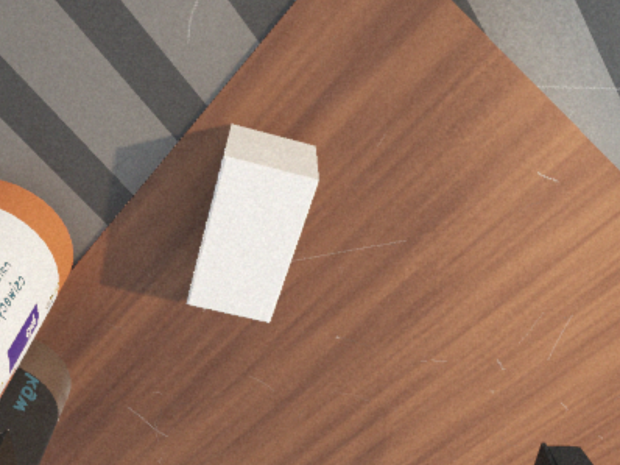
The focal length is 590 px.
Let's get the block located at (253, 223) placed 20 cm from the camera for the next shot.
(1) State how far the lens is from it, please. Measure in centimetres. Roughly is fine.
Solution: 17 cm
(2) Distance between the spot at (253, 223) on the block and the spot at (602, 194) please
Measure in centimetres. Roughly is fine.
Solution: 12 cm
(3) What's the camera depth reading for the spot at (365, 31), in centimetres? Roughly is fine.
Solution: 17 cm
